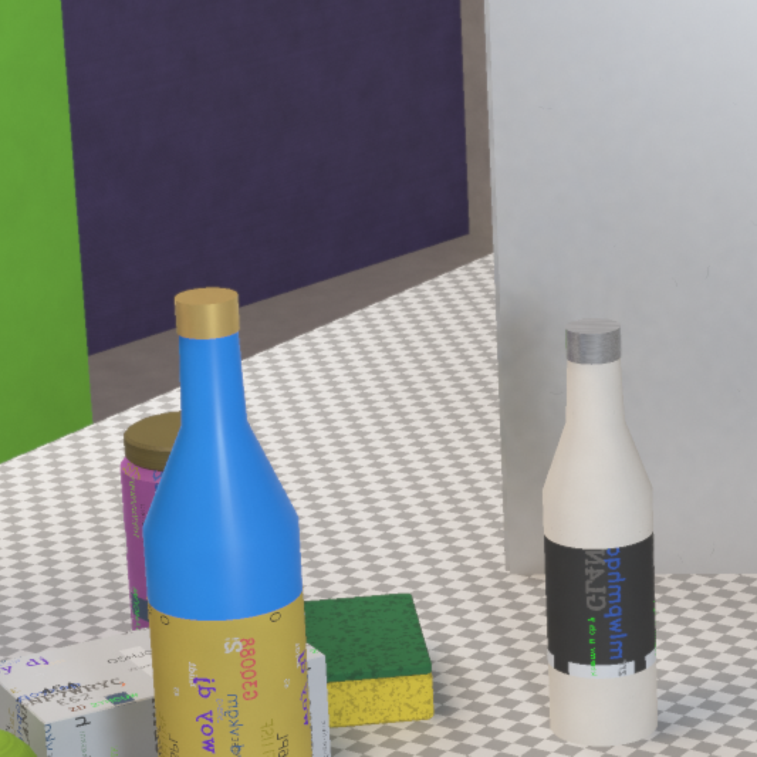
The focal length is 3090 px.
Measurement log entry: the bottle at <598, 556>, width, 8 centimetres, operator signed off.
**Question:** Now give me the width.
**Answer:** 8 centimetres

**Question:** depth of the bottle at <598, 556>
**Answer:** 227 centimetres

